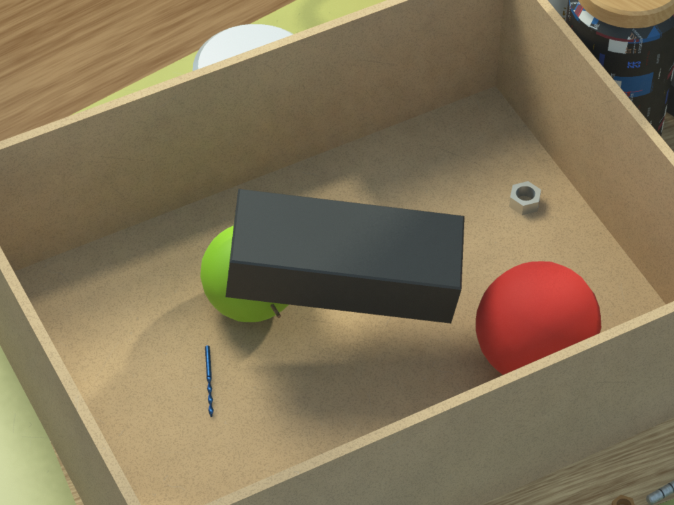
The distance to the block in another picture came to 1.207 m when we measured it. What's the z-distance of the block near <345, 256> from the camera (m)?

Roughly 1.27 m

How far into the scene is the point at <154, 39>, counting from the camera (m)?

Roughly 2.644 m

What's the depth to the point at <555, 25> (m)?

Roughly 1.369 m

